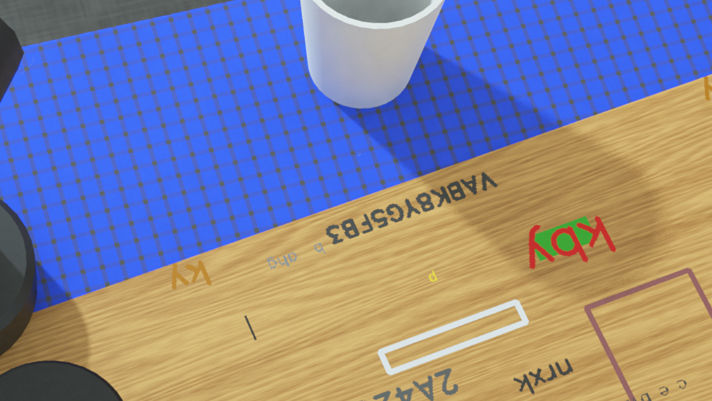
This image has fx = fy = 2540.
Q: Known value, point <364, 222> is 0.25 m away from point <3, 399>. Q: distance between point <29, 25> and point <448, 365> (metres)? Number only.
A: 0.921
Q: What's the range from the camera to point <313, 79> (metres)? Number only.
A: 1.31
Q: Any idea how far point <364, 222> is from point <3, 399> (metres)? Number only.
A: 0.25
